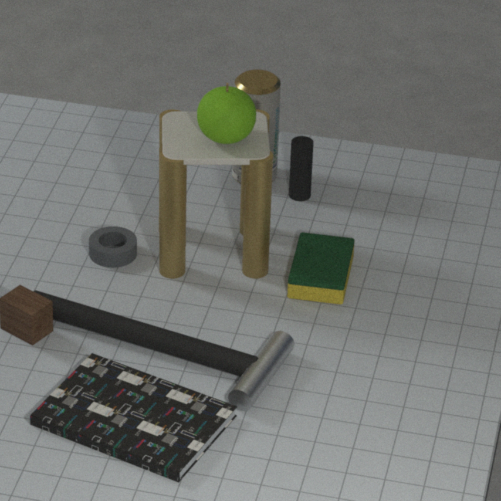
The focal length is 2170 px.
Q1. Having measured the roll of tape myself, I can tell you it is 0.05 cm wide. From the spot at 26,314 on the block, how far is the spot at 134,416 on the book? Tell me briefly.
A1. Straight line: 0.18m.

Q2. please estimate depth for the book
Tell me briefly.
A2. It's about 2.18m away.

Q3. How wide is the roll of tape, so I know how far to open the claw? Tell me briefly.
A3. Roughly 0.05m. The 0.05 cm figure must have the wrong number or unit.

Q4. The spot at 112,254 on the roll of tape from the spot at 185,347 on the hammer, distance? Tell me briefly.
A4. About 0.19m.

